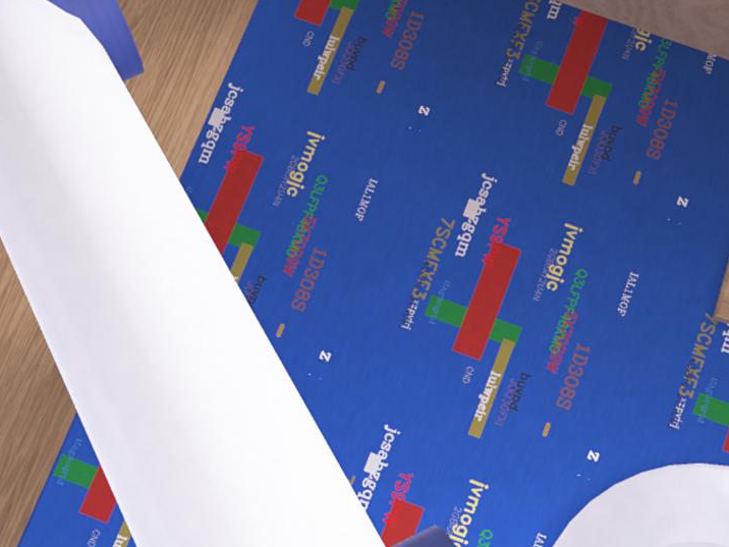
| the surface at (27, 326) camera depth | 2.03 m |
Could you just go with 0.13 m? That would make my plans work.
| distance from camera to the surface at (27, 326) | 2.03 m |
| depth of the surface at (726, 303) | 1.075 m |
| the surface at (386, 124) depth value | 1.127 m |
